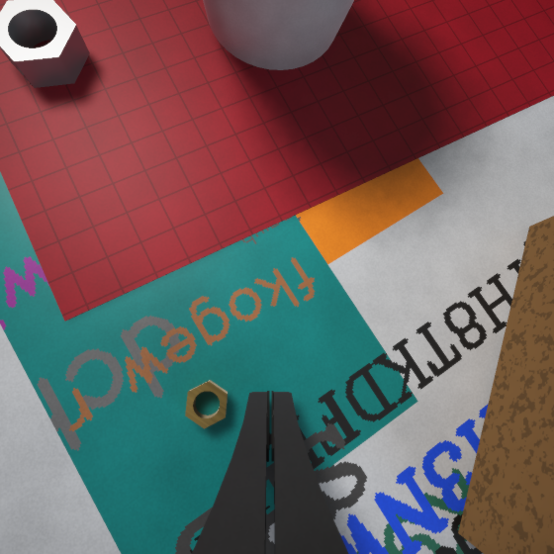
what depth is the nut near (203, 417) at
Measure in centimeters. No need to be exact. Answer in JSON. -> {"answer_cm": 12}
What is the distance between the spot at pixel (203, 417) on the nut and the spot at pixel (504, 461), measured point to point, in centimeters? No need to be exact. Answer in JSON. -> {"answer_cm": 10}
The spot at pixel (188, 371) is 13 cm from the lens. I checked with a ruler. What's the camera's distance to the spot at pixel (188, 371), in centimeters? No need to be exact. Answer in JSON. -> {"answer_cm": 13}
